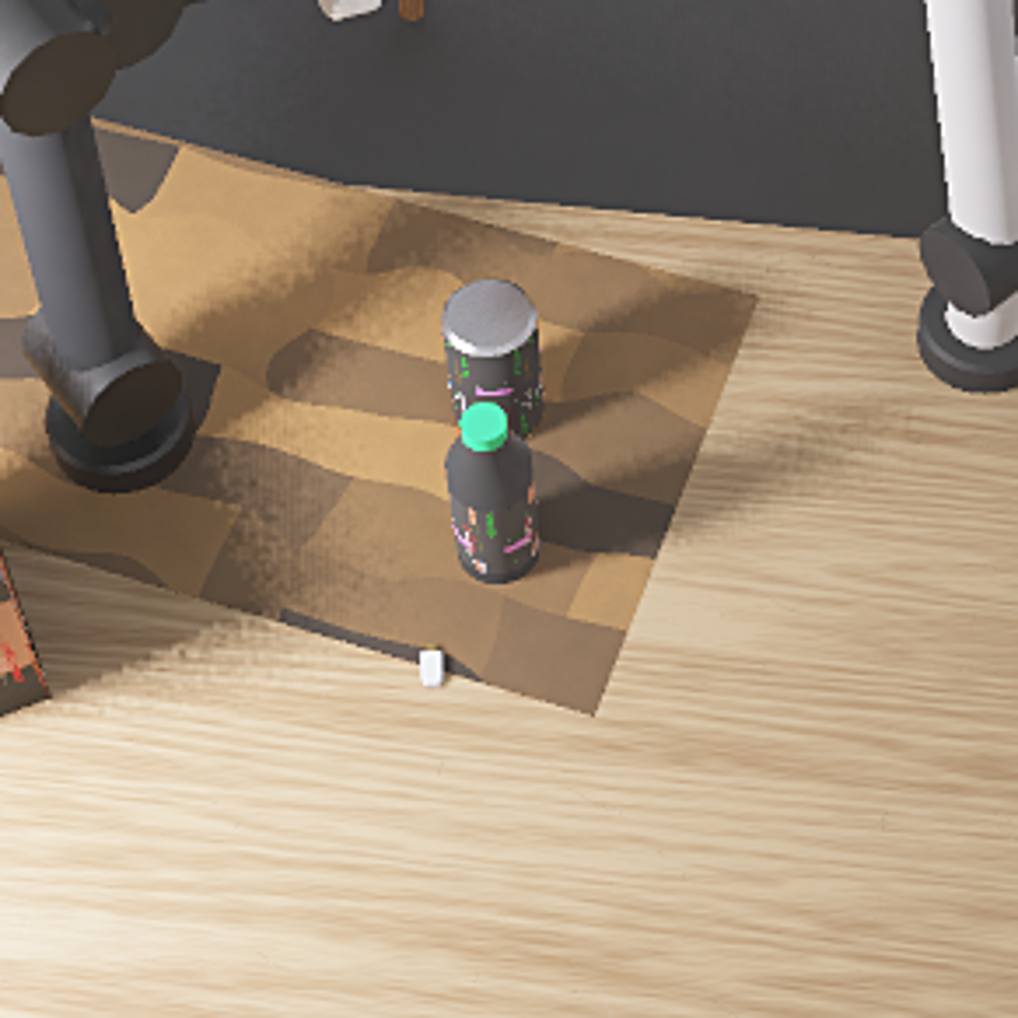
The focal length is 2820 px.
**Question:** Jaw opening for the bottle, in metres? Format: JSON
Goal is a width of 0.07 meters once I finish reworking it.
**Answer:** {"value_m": 0.06}

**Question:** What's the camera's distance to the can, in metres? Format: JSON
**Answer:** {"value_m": 1.94}

